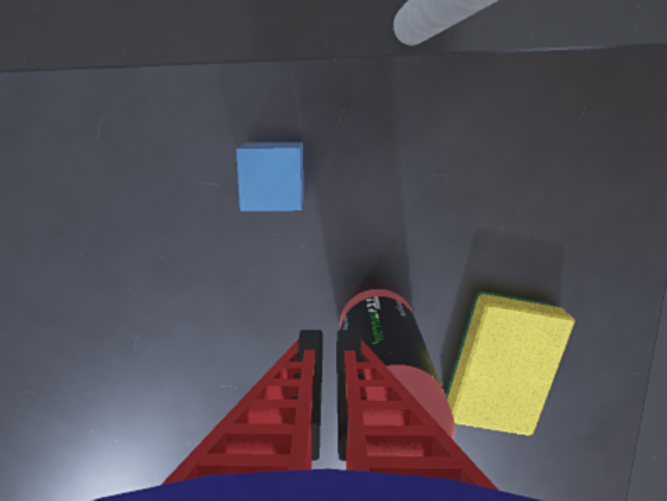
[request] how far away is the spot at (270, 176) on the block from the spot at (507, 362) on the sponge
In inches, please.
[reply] Estimated: 9.2 inches.
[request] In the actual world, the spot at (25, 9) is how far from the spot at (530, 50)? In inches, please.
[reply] My estimate is 49.4 inches.
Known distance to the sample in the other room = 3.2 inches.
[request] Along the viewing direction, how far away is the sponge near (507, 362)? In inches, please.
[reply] Somewhere near 15.3 inches.
